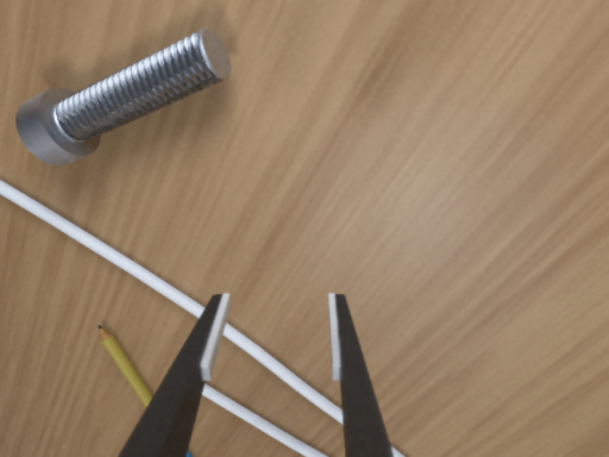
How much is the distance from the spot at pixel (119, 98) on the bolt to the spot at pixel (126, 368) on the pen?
About 180 millimetres.
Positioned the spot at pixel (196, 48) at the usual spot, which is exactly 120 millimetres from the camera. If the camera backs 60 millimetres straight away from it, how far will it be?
180 millimetres.
